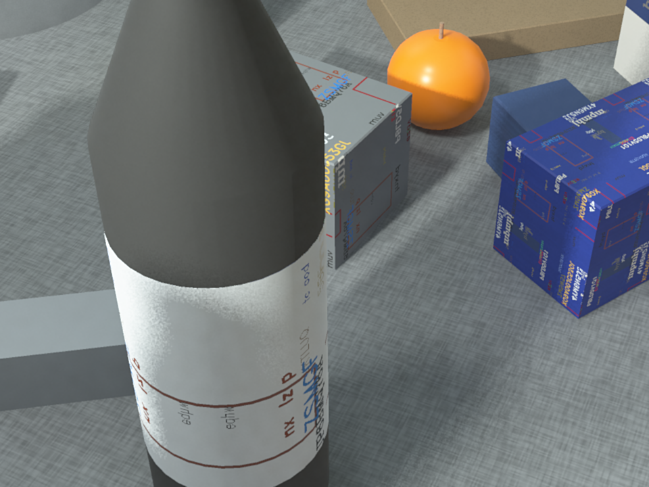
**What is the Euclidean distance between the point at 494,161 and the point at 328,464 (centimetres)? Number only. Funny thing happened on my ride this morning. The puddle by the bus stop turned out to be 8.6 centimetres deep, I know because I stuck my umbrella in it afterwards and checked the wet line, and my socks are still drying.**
23.8

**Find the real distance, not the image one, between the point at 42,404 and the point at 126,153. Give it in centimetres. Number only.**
21.8

